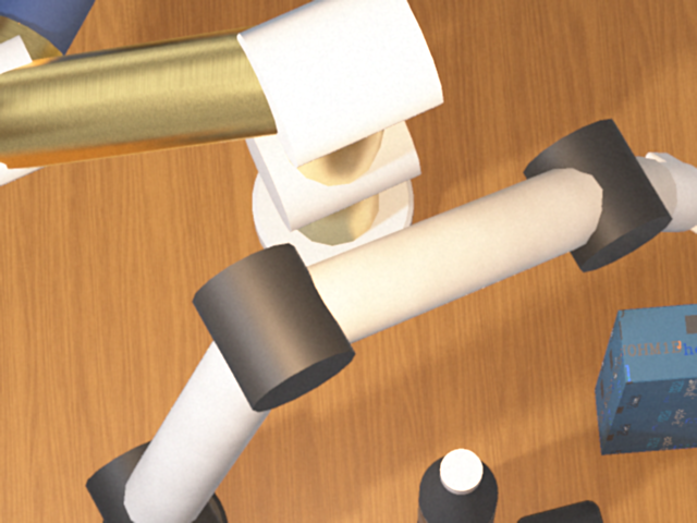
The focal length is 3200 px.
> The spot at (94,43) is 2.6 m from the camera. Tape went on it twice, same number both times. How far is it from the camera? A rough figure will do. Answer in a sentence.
The answer is 2.6 m.
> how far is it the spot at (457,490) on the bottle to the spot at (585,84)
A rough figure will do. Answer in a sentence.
I get 0.4 m.
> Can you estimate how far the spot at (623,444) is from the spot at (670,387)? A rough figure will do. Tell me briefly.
0.2 m
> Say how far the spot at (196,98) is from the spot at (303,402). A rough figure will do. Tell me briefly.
0.5 m
